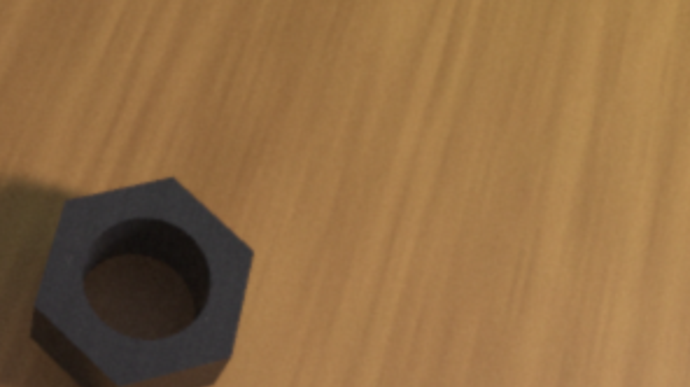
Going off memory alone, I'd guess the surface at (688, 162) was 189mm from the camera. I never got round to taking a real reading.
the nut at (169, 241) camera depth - 215mm
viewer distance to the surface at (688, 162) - 262mm
